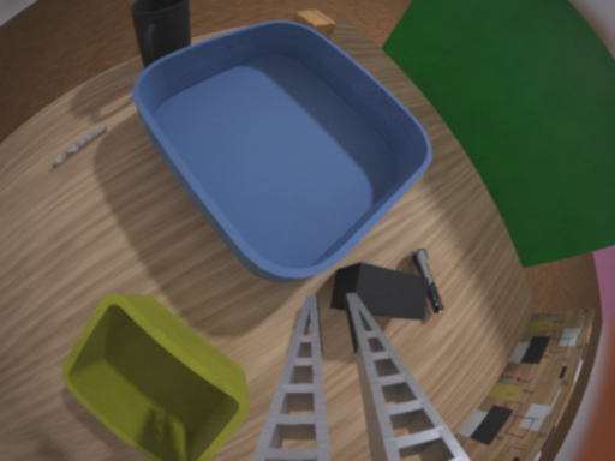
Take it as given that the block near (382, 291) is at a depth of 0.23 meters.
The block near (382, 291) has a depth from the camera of 0.23 meters.
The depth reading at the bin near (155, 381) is 0.198 meters.
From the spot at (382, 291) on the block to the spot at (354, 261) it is 0.072 meters.
